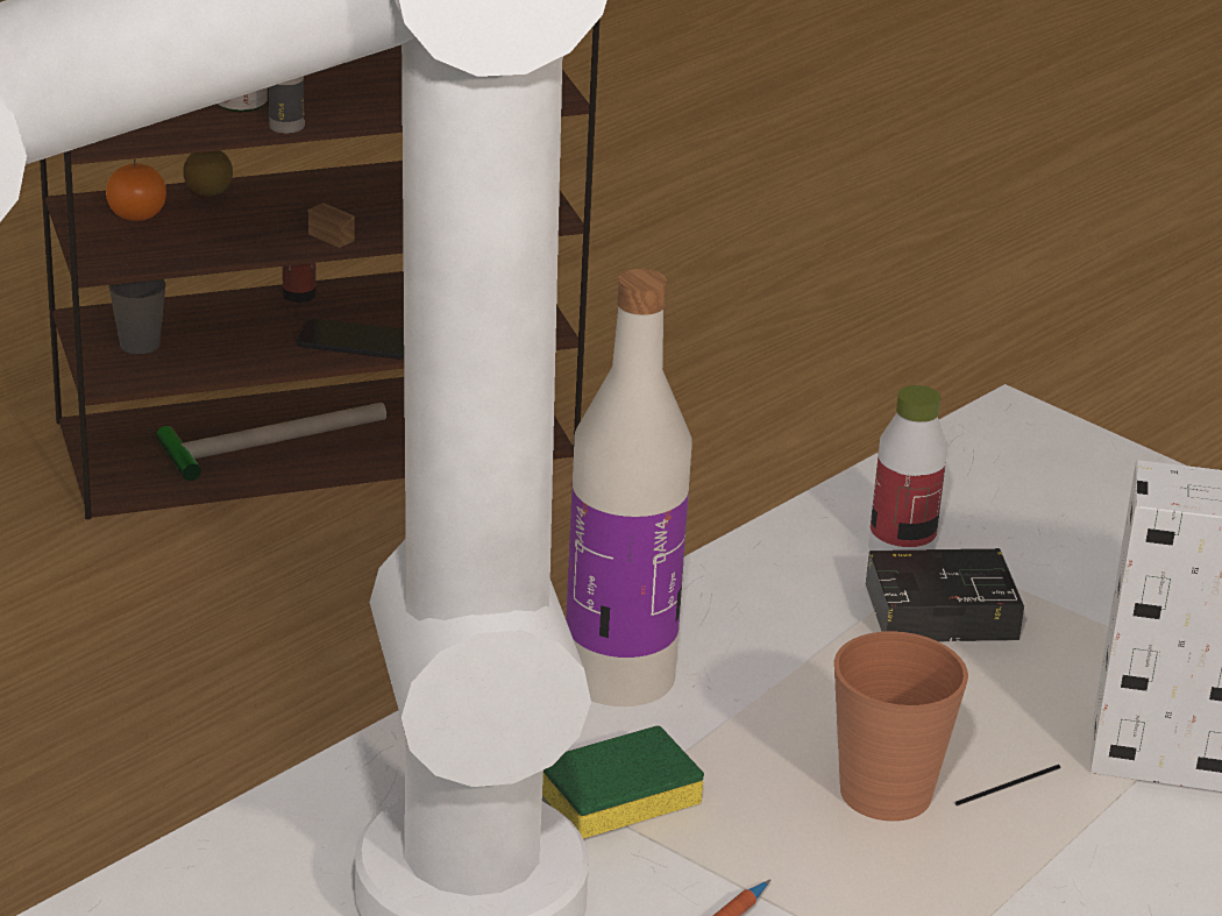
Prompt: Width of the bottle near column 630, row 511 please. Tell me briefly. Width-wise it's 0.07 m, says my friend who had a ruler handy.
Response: It's 0.07 m.

